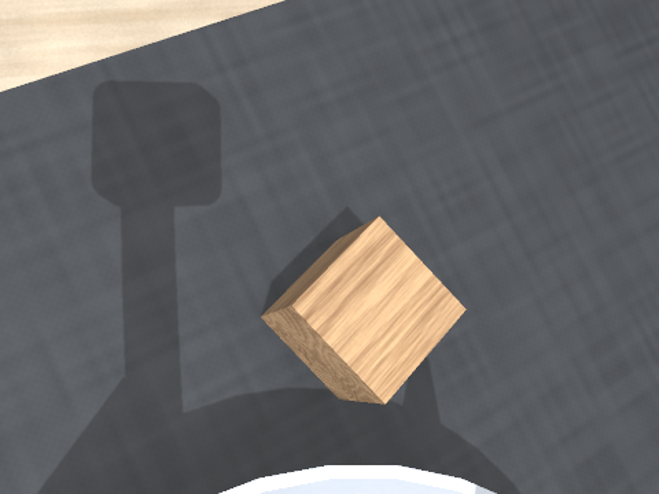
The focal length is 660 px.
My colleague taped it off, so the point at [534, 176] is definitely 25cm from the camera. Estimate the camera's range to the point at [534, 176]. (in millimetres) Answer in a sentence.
The depth is 250 millimeters.
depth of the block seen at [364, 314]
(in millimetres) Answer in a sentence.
The camera is 179 millimeters from the block seen at [364, 314].
